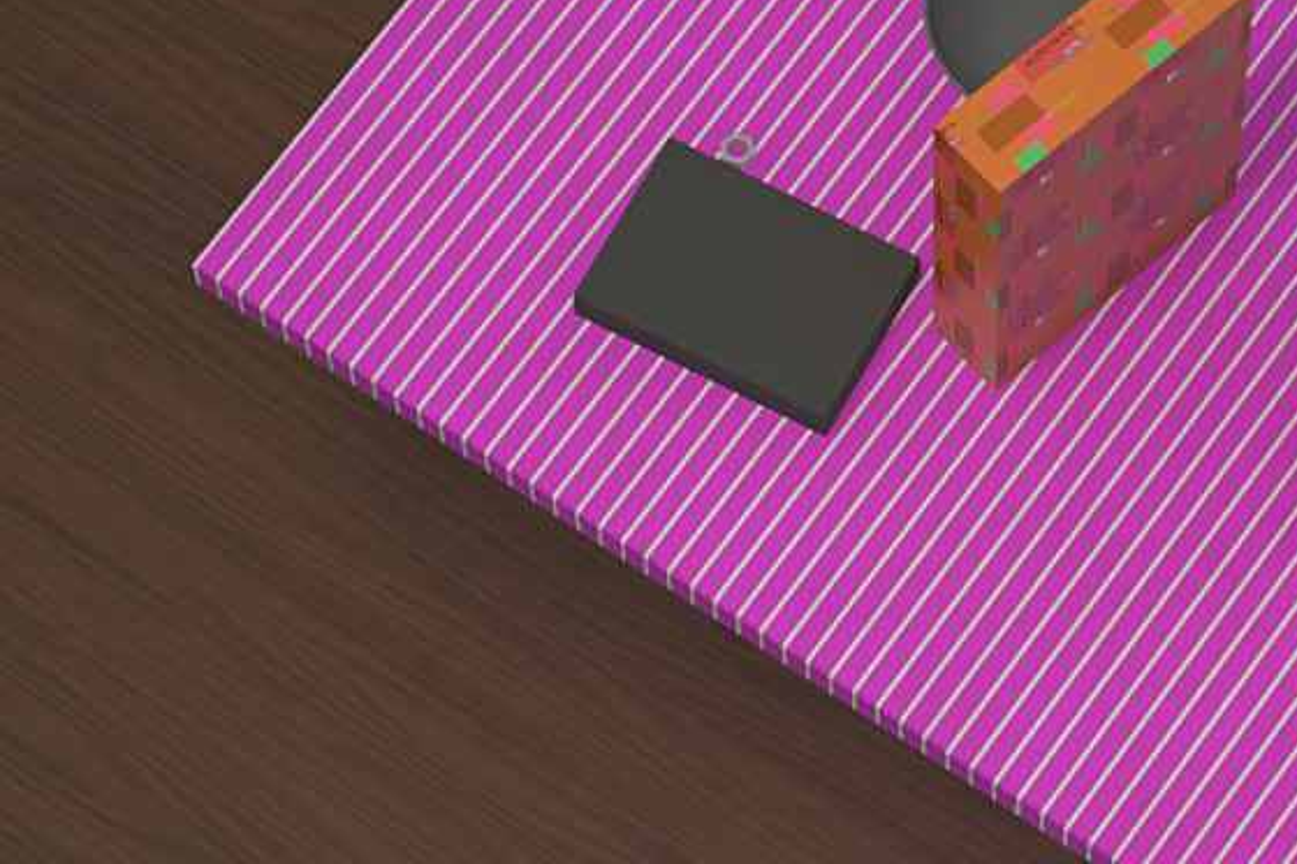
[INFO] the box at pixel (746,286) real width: 0.18 m
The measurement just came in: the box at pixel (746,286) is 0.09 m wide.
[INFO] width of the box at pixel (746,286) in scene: 0.09 m
